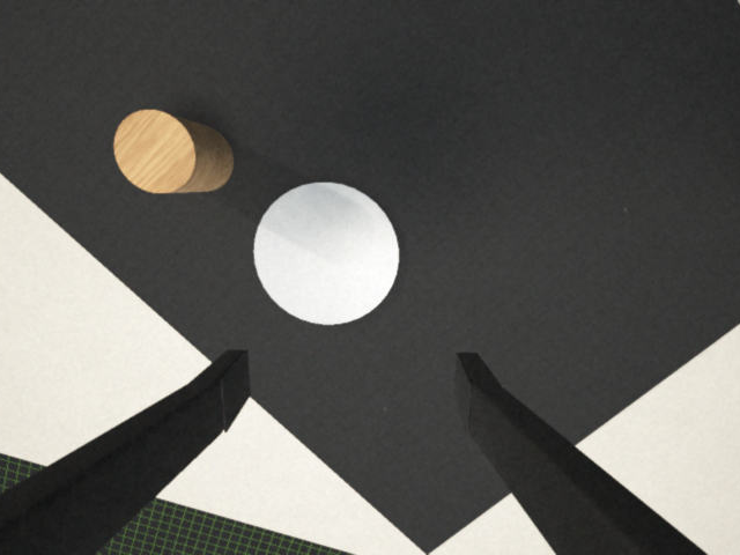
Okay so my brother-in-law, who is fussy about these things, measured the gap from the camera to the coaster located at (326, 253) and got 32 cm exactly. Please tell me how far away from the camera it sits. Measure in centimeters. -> 32 cm.
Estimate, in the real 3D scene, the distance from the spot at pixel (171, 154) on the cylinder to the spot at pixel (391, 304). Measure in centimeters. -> Around 19.1 cm.
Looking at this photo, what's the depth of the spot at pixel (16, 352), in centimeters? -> Around 35.6 cm.
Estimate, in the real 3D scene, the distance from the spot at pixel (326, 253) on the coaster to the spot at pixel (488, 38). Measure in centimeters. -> Around 20.1 cm.
